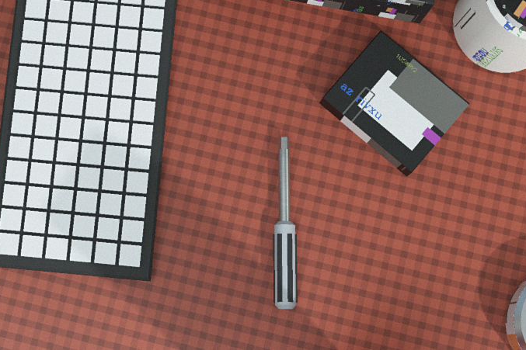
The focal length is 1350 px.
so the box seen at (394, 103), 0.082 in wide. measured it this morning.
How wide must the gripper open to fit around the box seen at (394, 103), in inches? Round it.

About 4 in, going by the photo. Is 0.082 in a typo?

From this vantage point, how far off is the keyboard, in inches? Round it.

~43 in.

